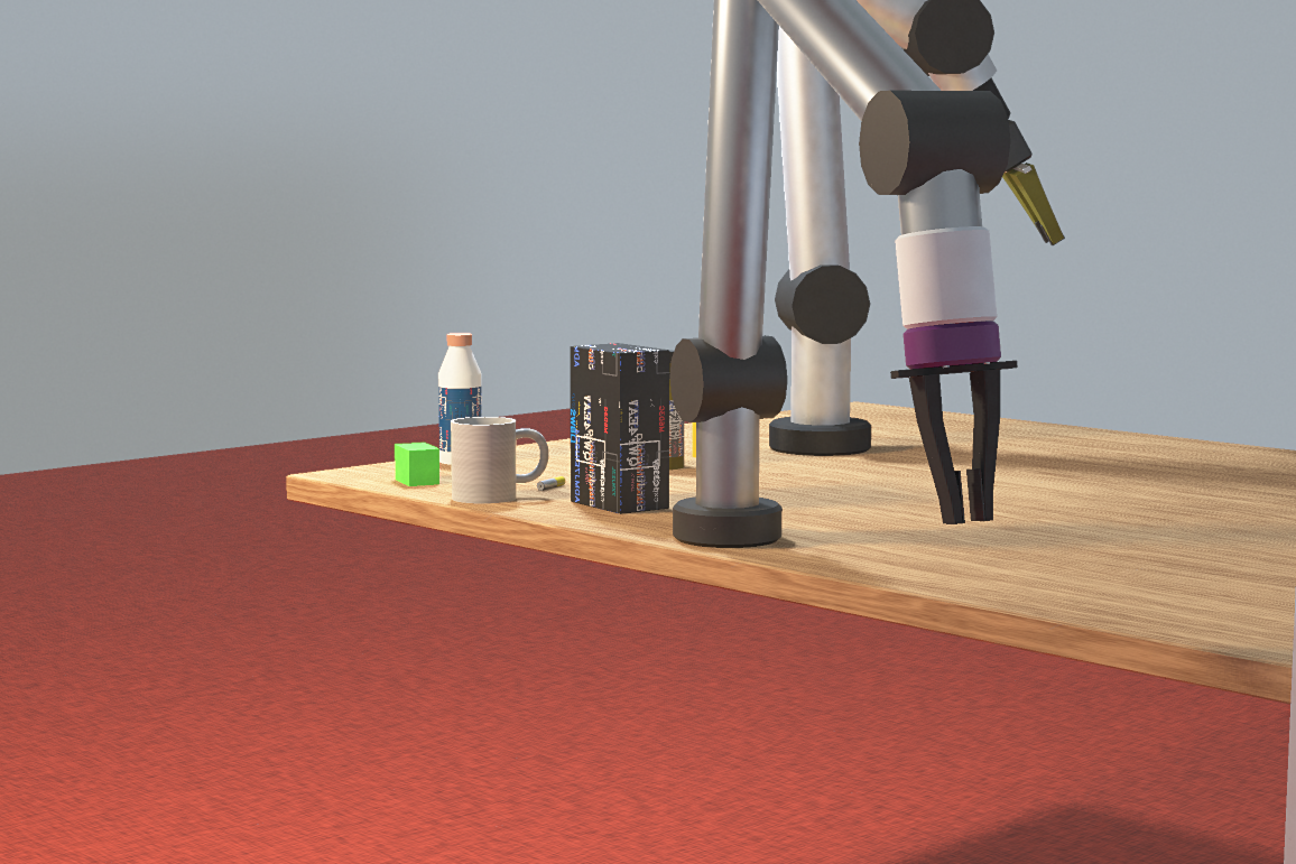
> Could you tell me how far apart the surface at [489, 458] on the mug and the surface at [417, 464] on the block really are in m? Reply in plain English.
0.15 meters or so.
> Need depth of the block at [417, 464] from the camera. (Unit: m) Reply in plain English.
The depth is 2.45 meters.
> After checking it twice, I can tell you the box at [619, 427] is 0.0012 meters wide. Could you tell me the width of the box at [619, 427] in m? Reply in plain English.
About 0.11 meters, going by the photo. Is 0.0012 meters a typo?
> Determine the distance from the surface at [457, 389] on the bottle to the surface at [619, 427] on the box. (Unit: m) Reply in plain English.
I'd say 0.4 meters.
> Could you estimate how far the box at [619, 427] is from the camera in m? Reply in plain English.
About 2.25 meters.
